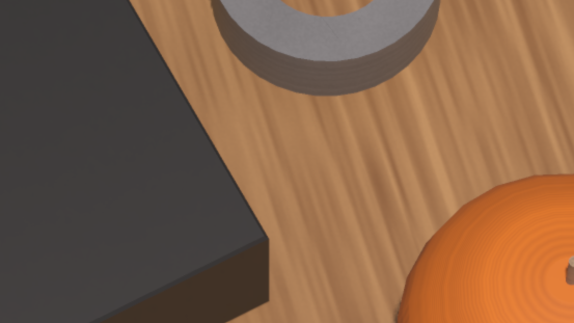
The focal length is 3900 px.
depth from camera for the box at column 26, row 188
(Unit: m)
approximately 0.873 m
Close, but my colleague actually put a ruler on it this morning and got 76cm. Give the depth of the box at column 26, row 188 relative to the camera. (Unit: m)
0.76 m
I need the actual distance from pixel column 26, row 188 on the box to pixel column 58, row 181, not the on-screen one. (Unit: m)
approximately 0.006 m
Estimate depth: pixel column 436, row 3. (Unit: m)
approximately 0.802 m
